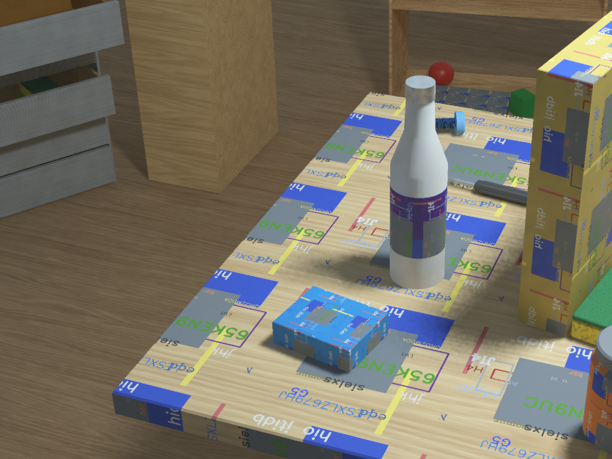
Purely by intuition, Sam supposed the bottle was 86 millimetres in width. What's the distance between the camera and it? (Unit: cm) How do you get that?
Actual span ≈ 5.8 cm
Edge pixels: (390, 182), (446, 182)
Span in the image = 446 − 390 = 56 px
Focal length ≈ 1180 px
Depth = focal length × actual span / span in the image = 1180 × 5.8 / 56 = 122.2 cm
